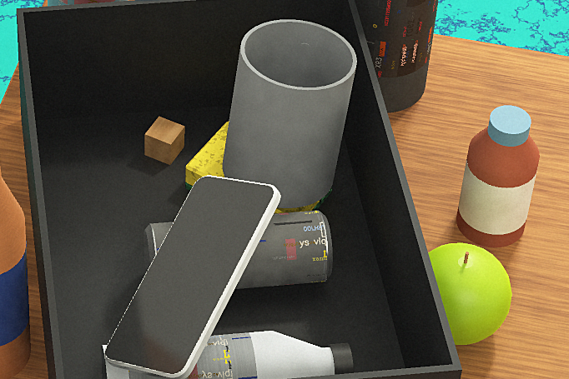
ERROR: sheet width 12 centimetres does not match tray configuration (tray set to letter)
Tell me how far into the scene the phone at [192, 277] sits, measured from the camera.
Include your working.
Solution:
Physical size ≈ 15.6 cm
Endpoints: (142, 373), (241, 179)
Size in the image = sqrt((241 - 142)^2 + (373 - 179)^2) = 218 px
Focal length ≈ 2000 px
Depth = focal length * physical size / size in the image = 2000 * 15.6 / 218 = 143.1 cm
